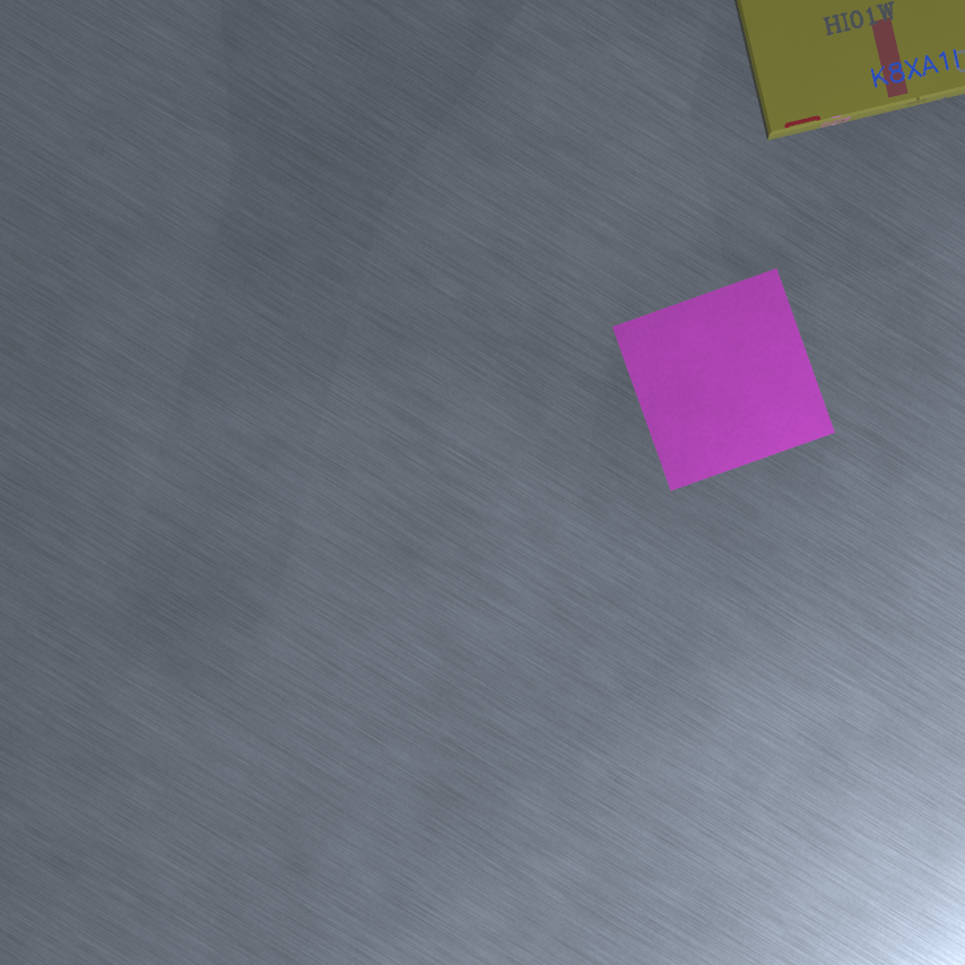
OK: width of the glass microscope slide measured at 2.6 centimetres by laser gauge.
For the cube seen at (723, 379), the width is 4 centimetres.
